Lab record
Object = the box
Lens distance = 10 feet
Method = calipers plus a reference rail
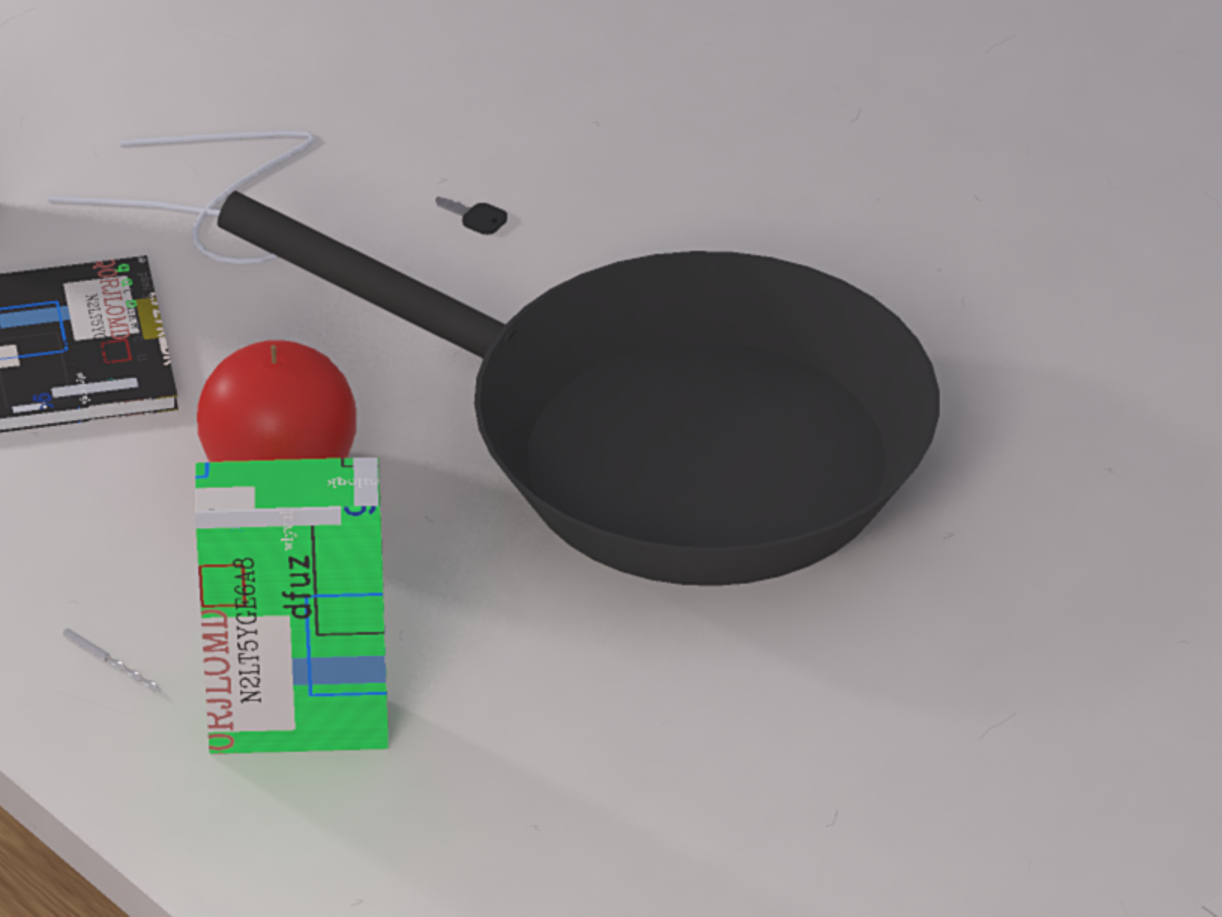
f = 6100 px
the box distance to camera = 10 feet.
